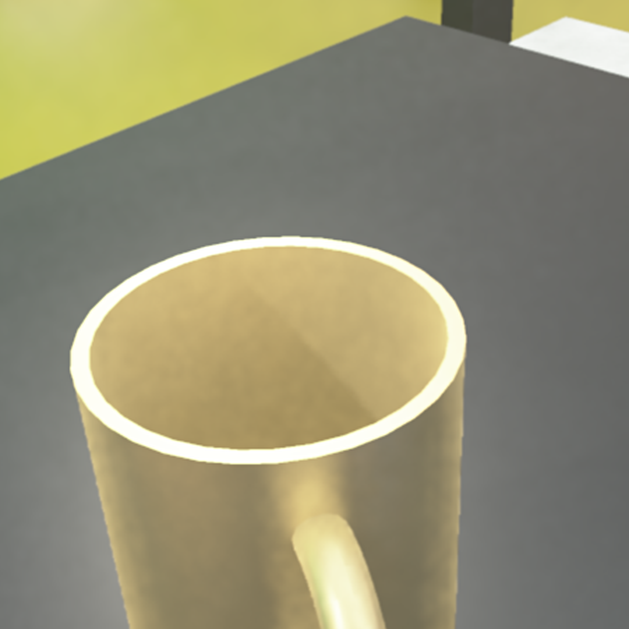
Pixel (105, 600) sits 28 centimetres from the camera.
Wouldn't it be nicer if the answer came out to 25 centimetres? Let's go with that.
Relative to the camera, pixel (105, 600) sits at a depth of 28 centimetres.
